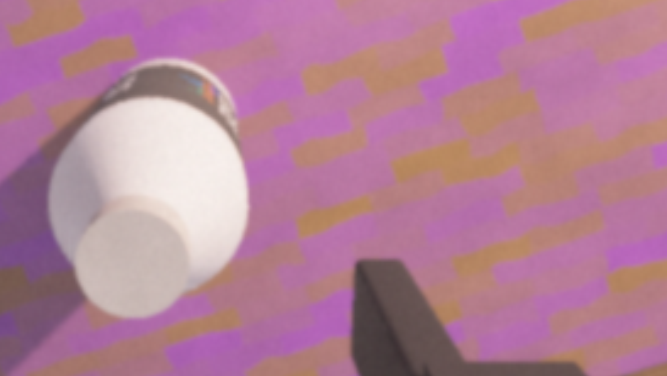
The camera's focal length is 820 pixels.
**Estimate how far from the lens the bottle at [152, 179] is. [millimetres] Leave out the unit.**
231

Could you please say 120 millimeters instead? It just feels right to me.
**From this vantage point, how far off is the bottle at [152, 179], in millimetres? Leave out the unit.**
231

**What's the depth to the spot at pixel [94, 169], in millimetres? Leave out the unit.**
237

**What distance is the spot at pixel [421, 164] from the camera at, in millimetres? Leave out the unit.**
391

